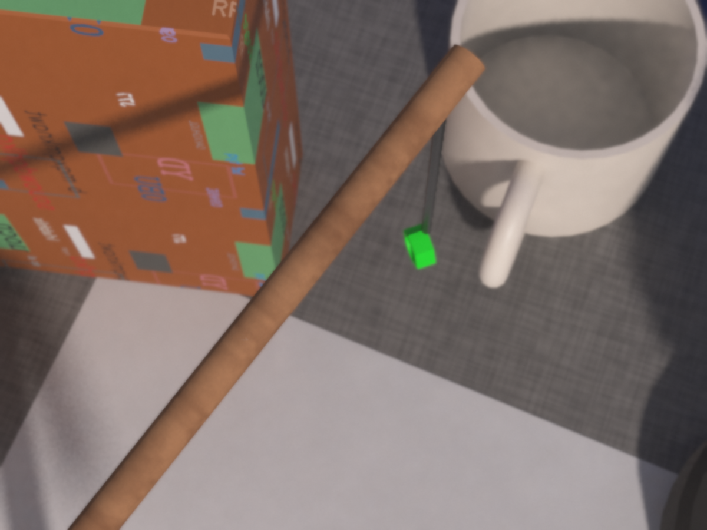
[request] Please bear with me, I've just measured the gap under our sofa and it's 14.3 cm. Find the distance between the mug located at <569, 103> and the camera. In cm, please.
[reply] 53.4 cm
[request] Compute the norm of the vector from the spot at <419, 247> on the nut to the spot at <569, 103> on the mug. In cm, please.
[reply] 19.7 cm
